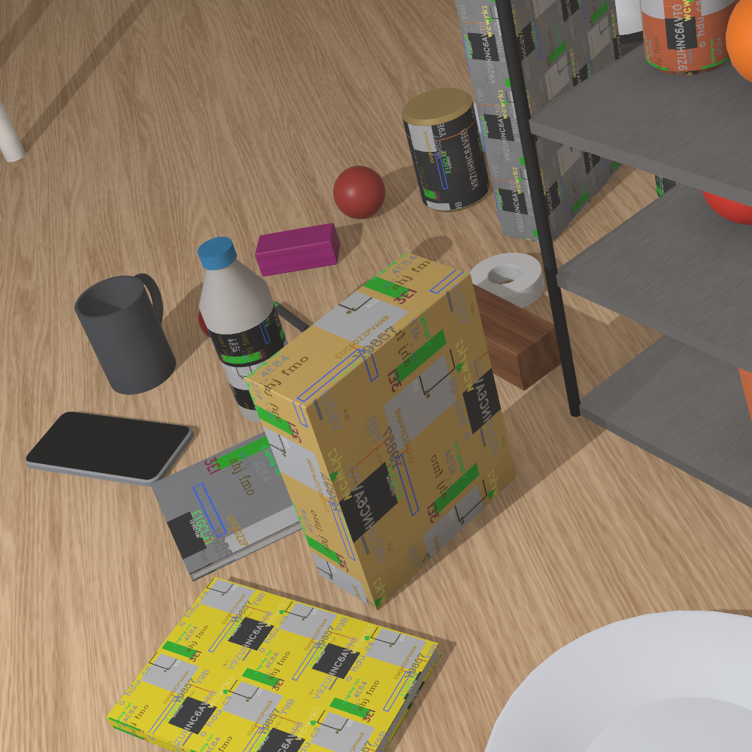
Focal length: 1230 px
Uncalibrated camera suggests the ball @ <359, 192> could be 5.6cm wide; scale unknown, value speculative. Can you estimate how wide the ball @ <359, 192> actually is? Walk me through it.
Distance: about 130.5 cm
Endpoints: (333, 192), (385, 192)
Span in pixels = 385 - 333 = 52 px
Real span = distance * span in pixels / focal length = 130.5 * 52 / 1230 = 5.5 cm
